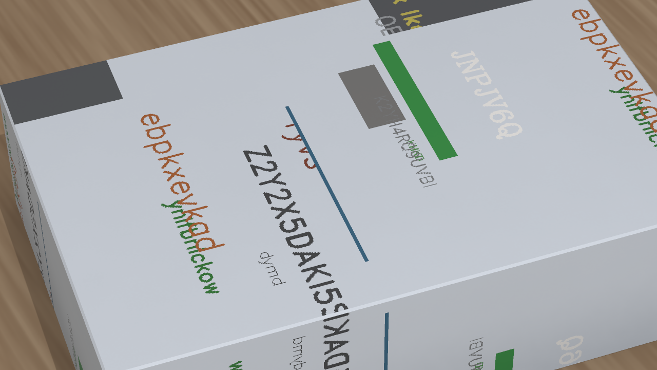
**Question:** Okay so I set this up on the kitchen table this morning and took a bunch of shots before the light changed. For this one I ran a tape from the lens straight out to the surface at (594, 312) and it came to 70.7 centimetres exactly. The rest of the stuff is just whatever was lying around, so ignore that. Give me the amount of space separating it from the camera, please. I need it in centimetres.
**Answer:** 70.7

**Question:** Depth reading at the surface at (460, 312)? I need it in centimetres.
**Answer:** 68.1

